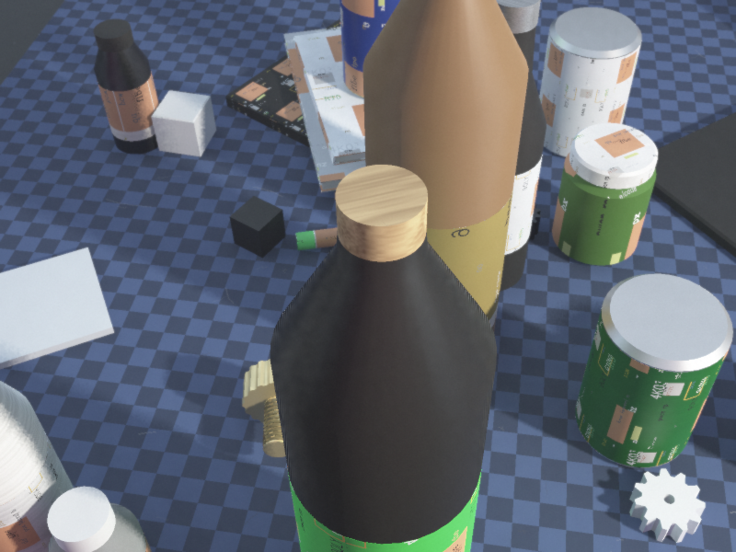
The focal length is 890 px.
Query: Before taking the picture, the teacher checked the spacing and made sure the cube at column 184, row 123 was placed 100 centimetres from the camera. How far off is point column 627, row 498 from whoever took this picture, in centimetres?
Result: 72.4
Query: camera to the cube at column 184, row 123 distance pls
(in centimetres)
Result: 100
